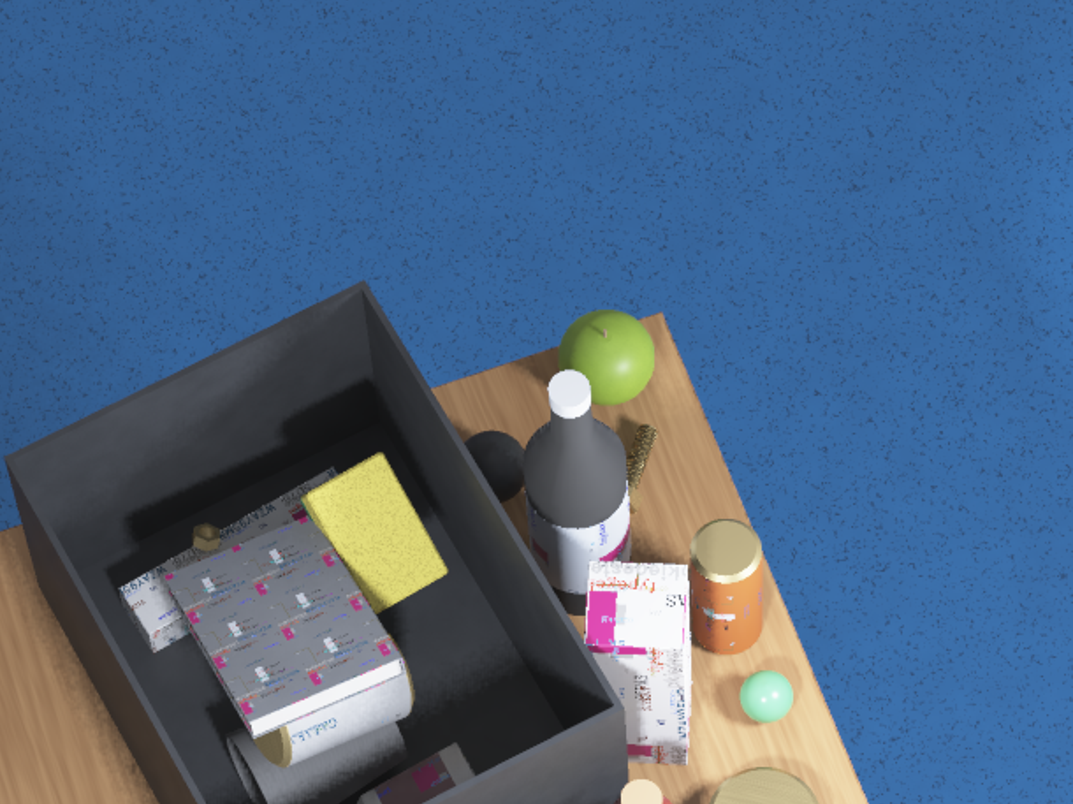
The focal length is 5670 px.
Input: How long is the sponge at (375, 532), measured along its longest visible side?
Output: 10 centimeters.
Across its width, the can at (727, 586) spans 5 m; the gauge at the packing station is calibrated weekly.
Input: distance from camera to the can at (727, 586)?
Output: 418 centimeters.
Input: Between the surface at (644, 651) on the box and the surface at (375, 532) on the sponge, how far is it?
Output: 24 centimeters.
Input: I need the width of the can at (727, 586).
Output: That 5 m doesn't fit this picture. I'd estimate 5 centimeters.
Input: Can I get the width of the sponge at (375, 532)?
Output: 6 centimeters.
